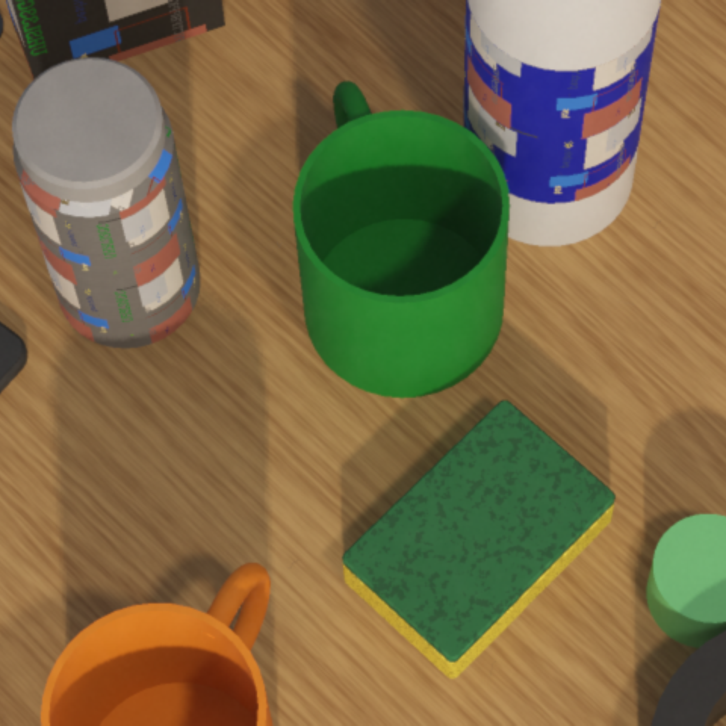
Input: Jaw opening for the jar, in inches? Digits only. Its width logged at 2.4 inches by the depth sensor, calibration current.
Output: 2.4
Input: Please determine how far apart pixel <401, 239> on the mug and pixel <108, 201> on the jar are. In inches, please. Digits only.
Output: 7
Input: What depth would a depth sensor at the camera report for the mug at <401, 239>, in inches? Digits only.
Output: 43.5
